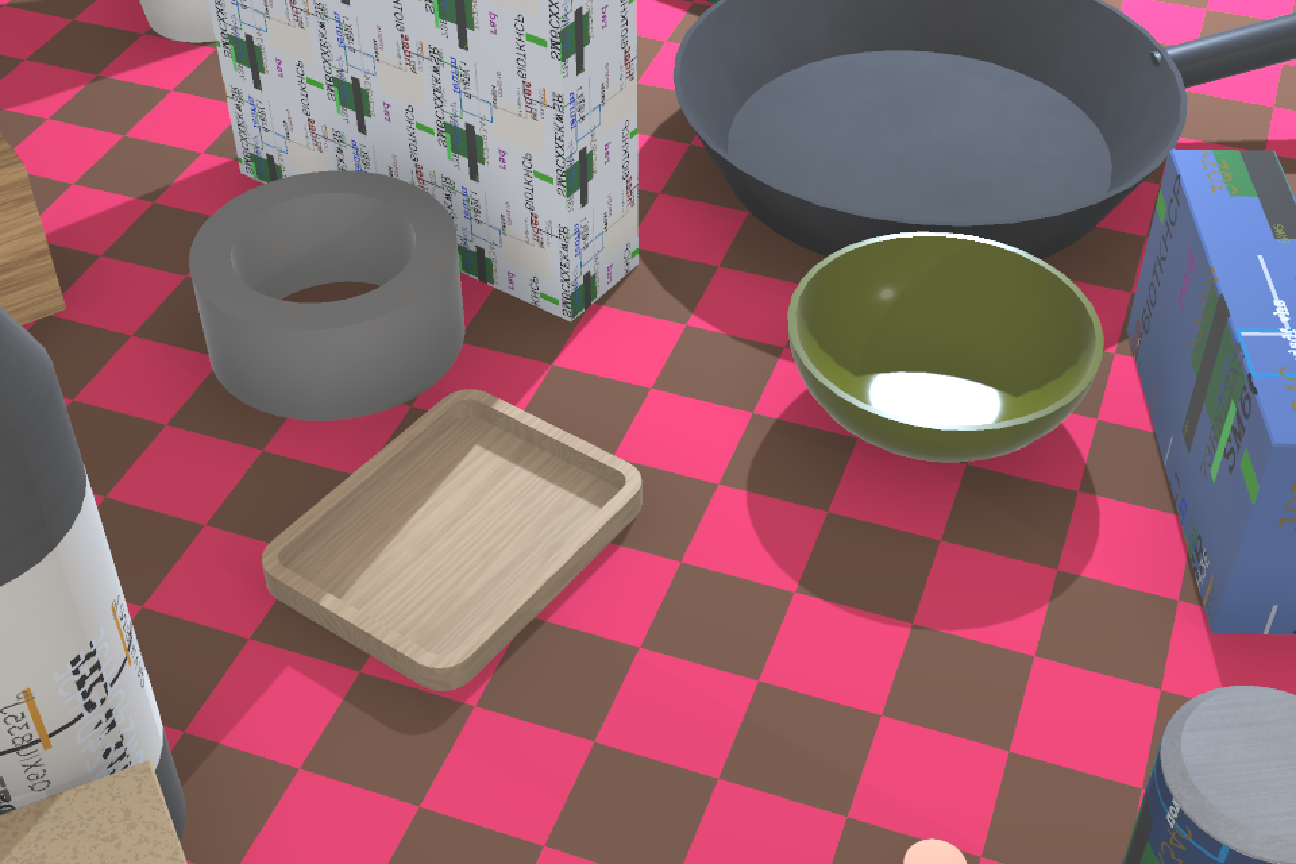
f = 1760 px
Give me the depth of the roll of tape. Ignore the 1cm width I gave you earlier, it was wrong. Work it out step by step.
Real size: about 10.5 cm
Endpoints: (199, 308), (459, 282)
Size in pixels = sqrt((459 - 199)^2 + (308 - 282)^2) = 261 px
Distance = focal length * real size / size in pixels = 1760 * 10.5 / 261 = 70.8 cm
